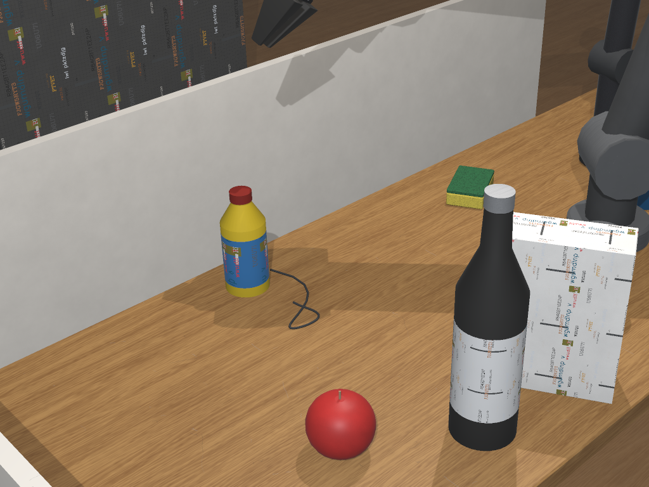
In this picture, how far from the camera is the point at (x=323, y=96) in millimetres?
1827 mm.
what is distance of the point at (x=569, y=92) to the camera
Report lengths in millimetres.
3880 mm.
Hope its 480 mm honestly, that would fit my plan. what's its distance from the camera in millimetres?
3880 mm.
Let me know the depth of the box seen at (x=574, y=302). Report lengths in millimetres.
1074 mm.
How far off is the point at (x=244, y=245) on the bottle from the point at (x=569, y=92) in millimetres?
2867 mm.
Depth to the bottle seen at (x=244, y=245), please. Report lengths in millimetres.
1293 mm.
